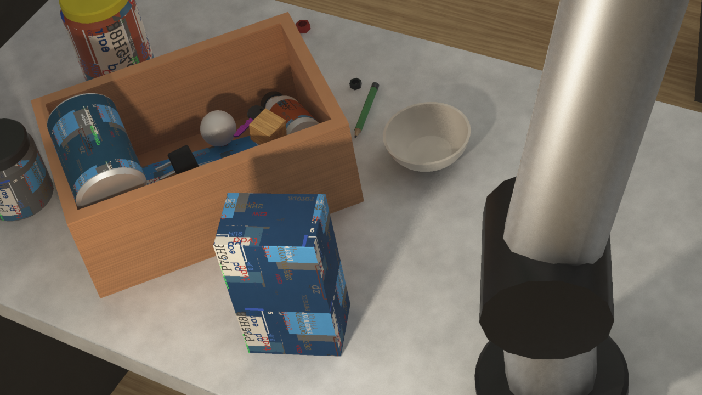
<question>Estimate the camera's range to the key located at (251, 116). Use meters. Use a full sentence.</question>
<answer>The key located at (251, 116) has a depth from the camera of 1.47 m.</answer>
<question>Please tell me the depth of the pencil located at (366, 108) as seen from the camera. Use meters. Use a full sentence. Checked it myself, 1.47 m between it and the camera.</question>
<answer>The depth of the pencil located at (366, 108) is 1.47 m.</answer>
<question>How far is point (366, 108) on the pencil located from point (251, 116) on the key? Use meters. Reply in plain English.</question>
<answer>Straight-line distance, point (366, 108) on the pencil to point (251, 116) on the key: 0.14 m.</answer>
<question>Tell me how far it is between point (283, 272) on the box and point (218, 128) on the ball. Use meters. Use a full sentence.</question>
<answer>The 3D distance between point (283, 272) on the box and point (218, 128) on the ball comes to 0.27 m.</answer>
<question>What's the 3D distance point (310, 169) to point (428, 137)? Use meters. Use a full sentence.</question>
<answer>Going straight from point (310, 169) to point (428, 137) covers 0.16 m.</answer>
